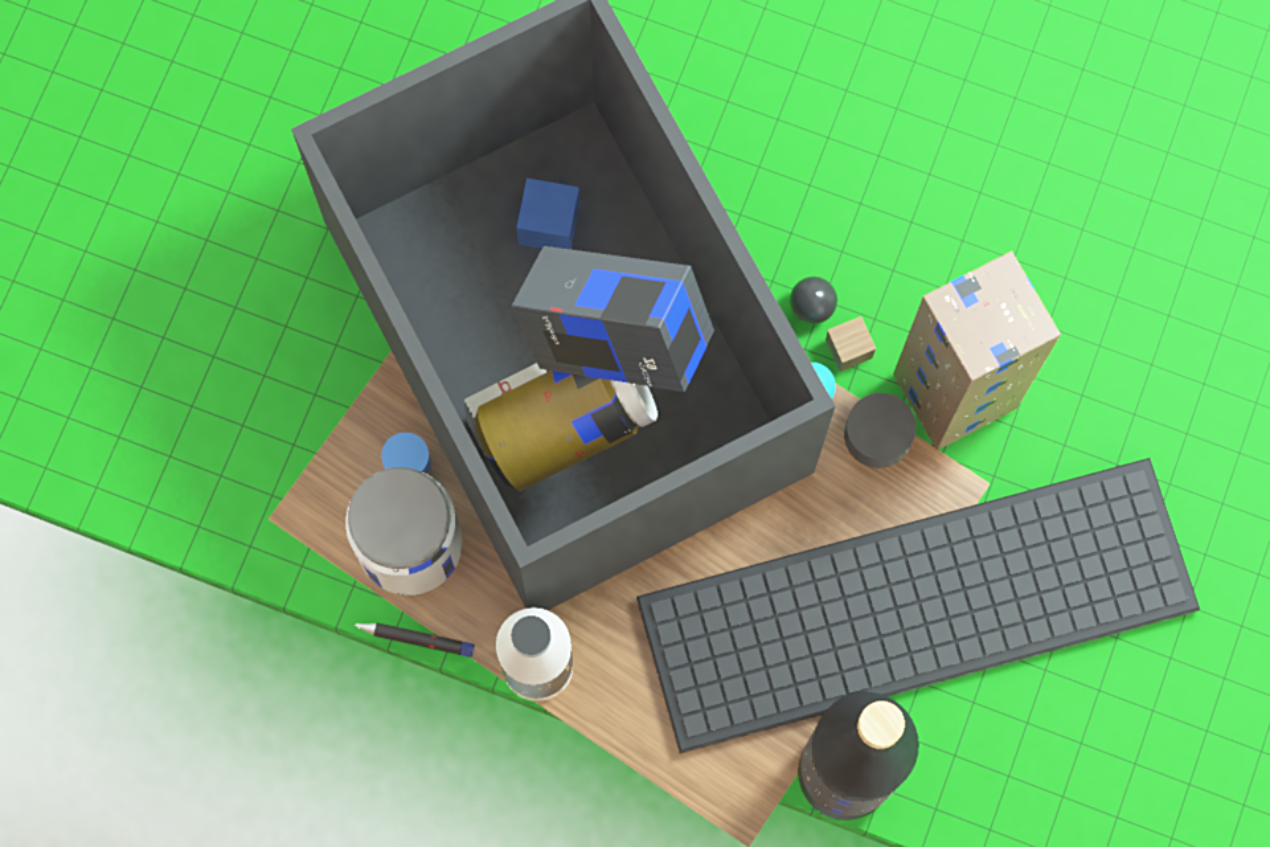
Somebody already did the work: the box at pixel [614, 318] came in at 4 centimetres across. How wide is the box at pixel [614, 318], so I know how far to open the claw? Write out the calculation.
Actual size ≈ 4.0 cm (from the question)
There's nothing to calculate: the width is 4.0 cm.
